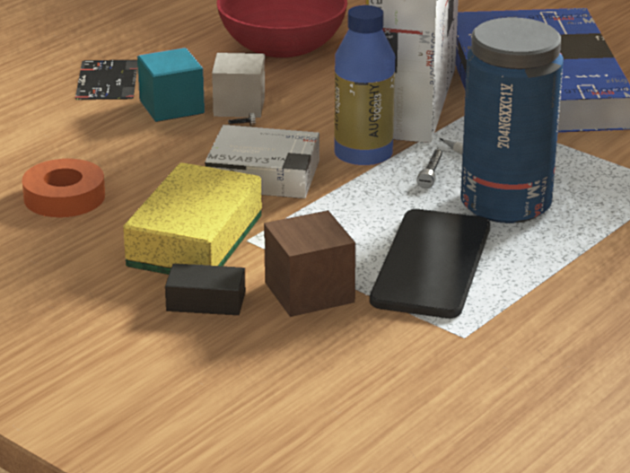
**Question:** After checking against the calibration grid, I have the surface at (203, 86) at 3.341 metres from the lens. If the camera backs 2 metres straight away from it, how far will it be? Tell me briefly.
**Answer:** That comes to 5.341 metres.

